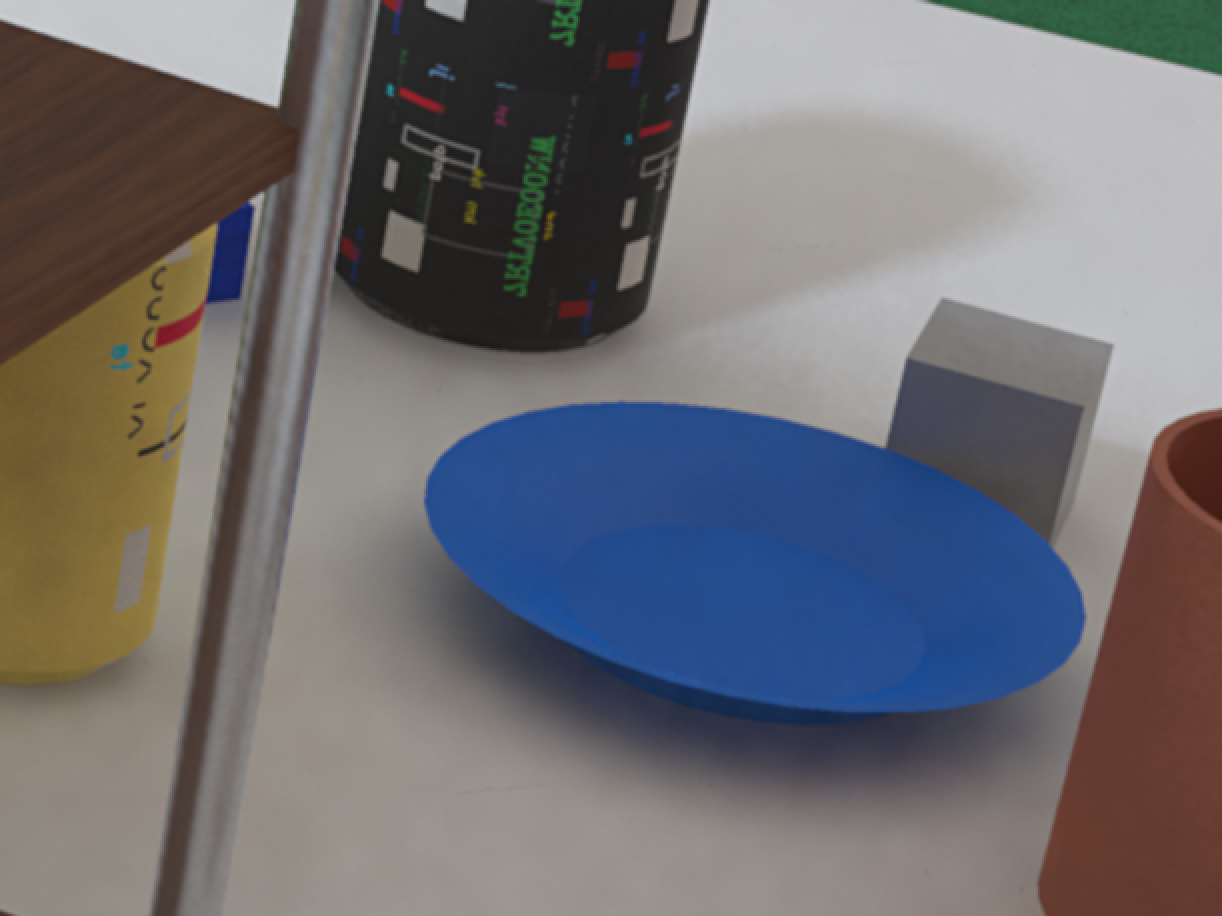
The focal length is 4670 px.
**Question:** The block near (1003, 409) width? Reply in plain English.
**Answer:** Just about 4.3 cm.

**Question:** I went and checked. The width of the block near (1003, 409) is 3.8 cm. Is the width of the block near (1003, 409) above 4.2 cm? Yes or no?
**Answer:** no

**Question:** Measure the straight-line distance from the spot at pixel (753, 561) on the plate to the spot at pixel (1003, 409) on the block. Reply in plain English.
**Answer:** 6 cm

